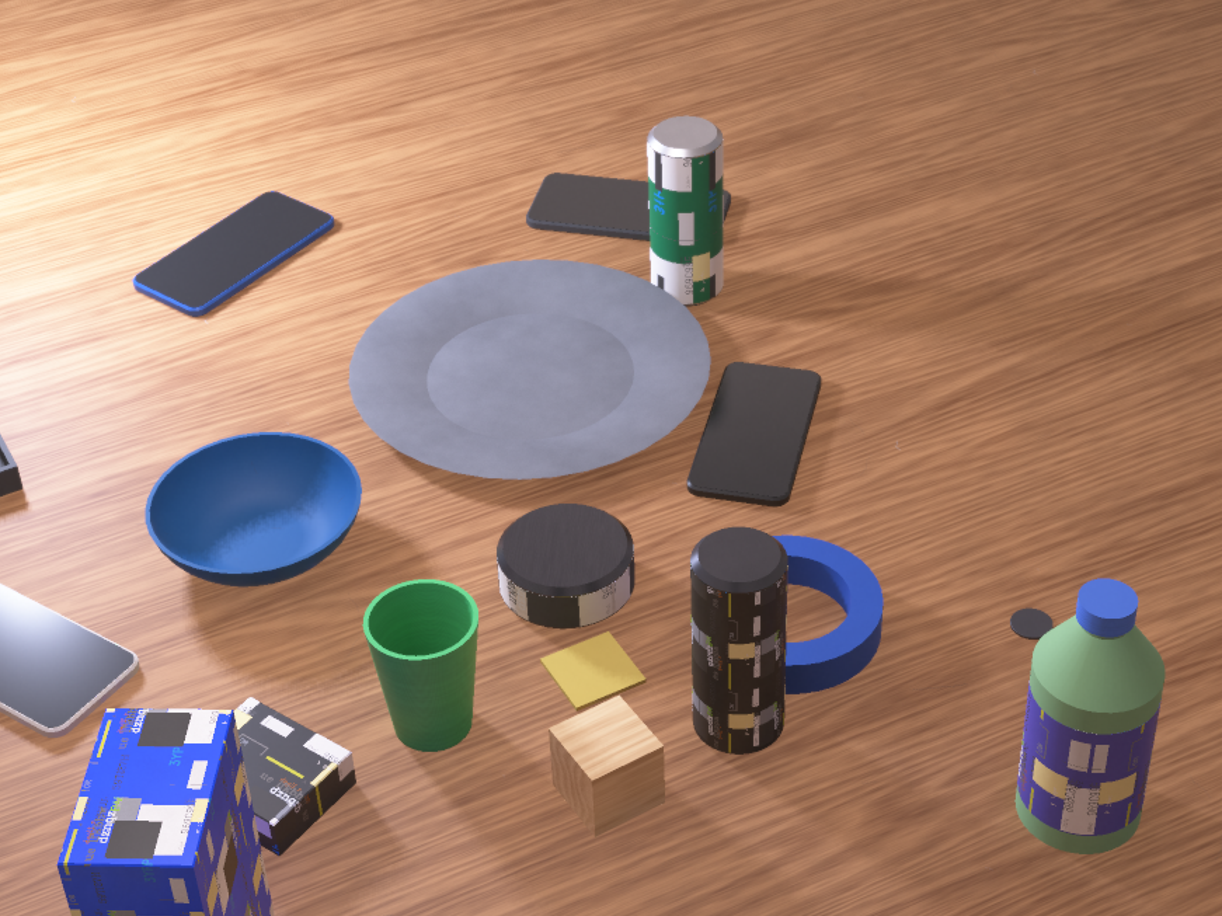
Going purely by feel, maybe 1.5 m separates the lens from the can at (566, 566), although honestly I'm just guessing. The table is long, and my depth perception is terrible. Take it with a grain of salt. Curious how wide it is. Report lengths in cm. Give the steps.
Depth ≈ 133.9 cm
Edge pixels: (497, 566), (633, 566)
Size in pixels = 633 - 497 = 136 px
Focal length ≈ 2190 px
Actual size = depth · size in pixels / focal length = 133.9 · 136 / 2190 = 8.3 cm
